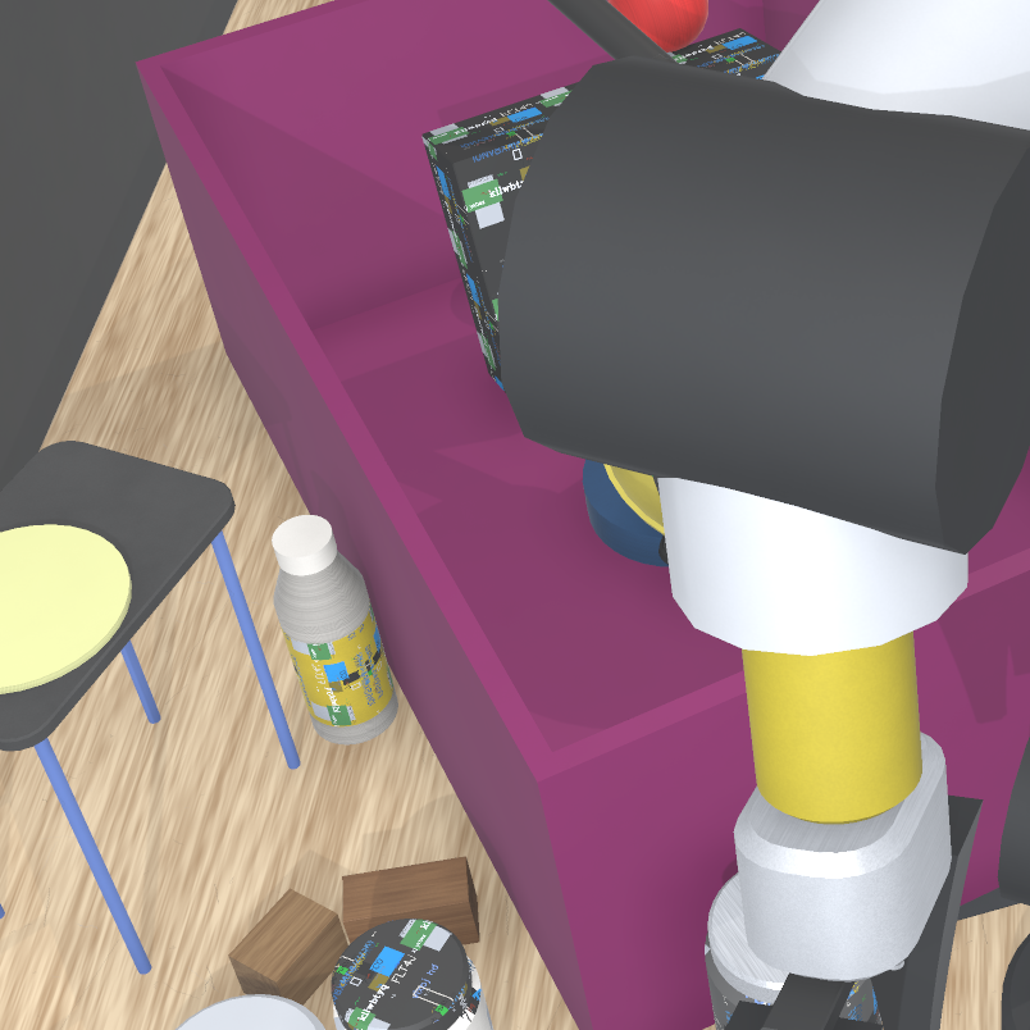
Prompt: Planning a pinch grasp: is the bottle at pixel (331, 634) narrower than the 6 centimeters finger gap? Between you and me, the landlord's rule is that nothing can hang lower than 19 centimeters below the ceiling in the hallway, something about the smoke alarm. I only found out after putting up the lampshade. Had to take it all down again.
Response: yep

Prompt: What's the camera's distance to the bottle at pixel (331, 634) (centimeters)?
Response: 116 centimeters

